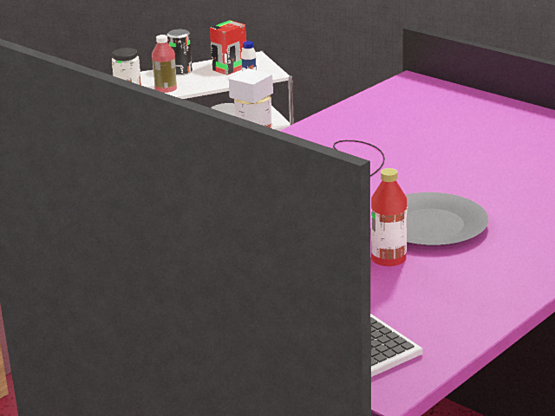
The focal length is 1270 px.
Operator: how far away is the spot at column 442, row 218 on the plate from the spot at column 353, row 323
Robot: 76 cm
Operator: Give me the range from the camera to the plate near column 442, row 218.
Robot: 246 cm
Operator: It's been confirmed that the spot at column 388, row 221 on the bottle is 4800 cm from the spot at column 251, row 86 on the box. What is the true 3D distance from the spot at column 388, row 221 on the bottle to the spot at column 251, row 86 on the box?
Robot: It looks closer to 42 cm, so I'd double-check that 4800 cm.
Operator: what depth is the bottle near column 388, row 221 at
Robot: 227 cm
